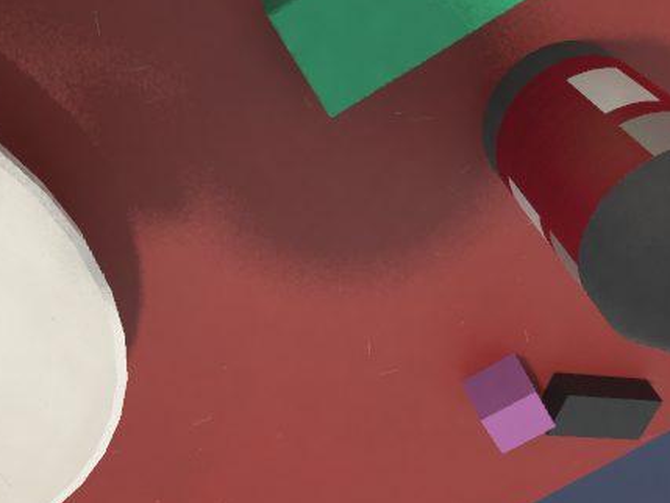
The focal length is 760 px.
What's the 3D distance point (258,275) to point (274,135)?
Somewhere around 57 millimeters.
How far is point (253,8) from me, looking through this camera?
About 239 millimeters from the camera.
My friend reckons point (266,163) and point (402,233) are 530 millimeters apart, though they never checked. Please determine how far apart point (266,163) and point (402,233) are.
The distance is about 60 millimeters.
